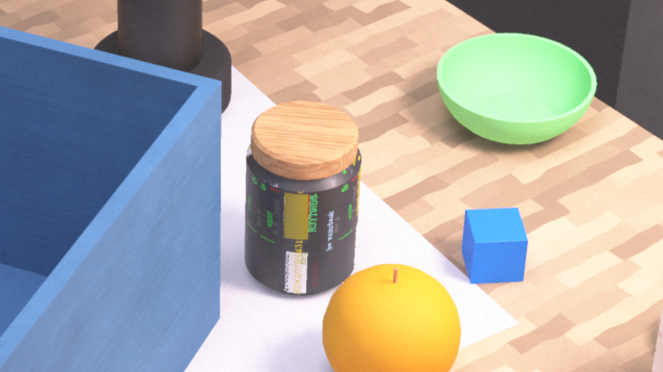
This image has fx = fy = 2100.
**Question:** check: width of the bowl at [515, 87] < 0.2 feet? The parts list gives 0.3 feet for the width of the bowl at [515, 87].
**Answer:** nope

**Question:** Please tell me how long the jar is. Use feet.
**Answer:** 0.3 feet

